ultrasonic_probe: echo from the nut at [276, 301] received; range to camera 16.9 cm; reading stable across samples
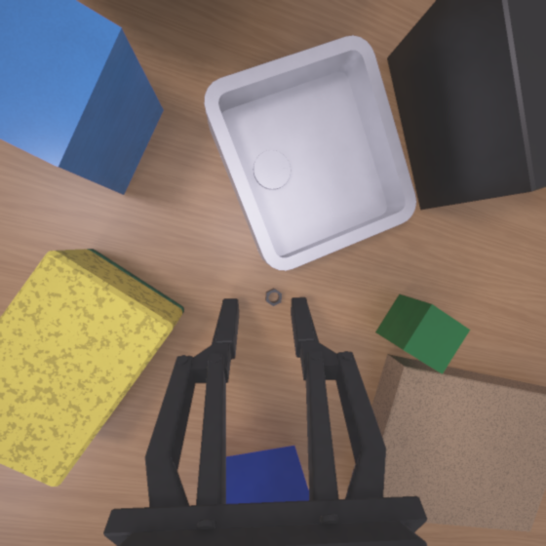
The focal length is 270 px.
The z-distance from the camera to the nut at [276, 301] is 16.9 cm.
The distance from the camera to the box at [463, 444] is 18.2 cm.
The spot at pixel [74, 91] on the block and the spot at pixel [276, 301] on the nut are 13 cm apart.
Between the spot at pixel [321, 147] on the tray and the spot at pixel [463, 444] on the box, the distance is 21.3 cm.
